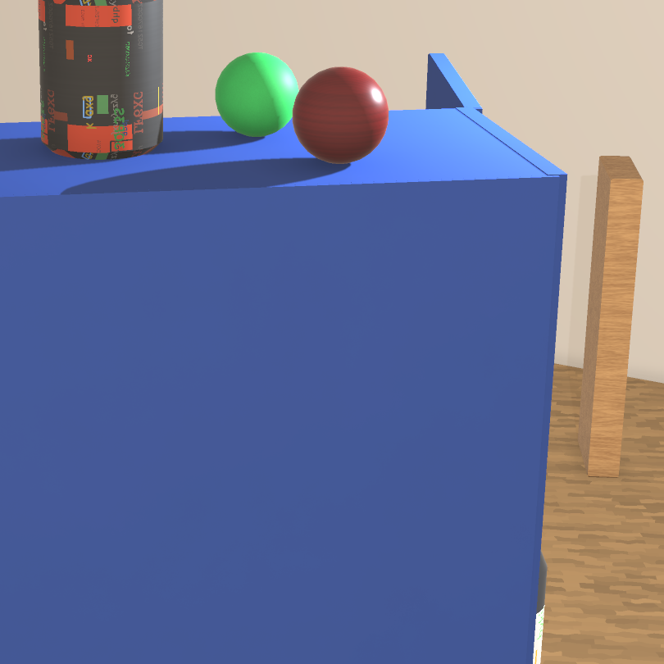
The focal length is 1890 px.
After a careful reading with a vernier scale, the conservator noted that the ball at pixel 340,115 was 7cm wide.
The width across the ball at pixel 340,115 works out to 7cm.
